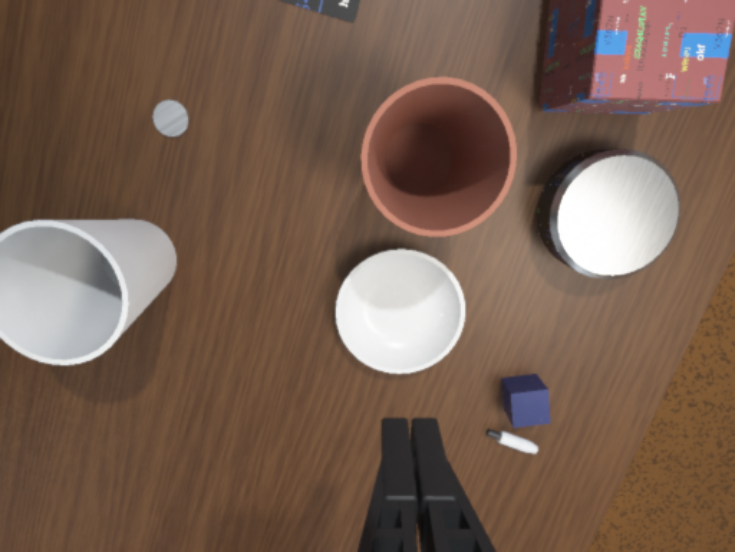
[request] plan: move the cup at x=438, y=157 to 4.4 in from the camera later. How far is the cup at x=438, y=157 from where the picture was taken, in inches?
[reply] 13.7 in
